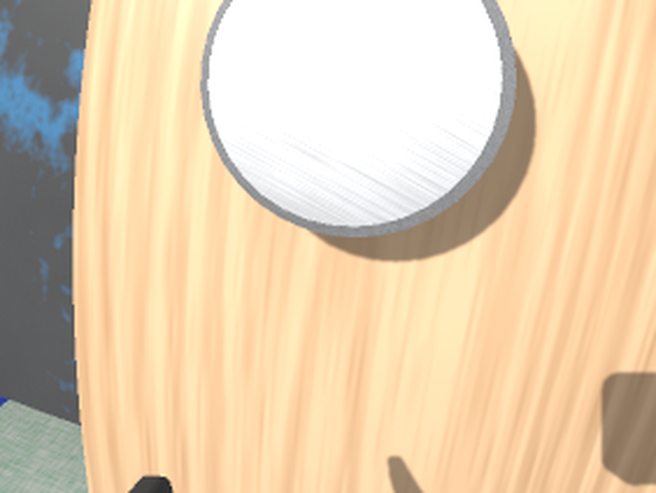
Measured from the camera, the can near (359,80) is 165 millimeters away.
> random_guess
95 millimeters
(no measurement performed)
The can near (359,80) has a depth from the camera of 165 millimeters.
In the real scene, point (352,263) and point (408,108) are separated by 66 millimeters, point to point.
